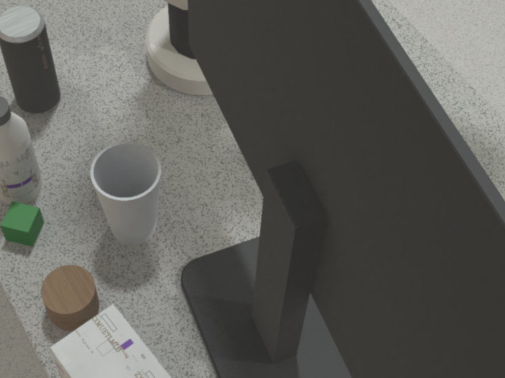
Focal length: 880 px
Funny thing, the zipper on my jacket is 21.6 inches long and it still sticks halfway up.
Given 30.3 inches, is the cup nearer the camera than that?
Nope.

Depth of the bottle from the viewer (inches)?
~35.1 inches.

